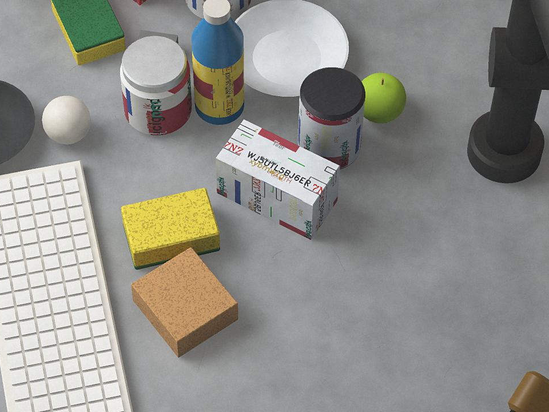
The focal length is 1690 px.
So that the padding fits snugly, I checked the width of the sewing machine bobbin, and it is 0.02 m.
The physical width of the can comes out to 0.07 m.
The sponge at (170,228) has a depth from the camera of 1.89 m.
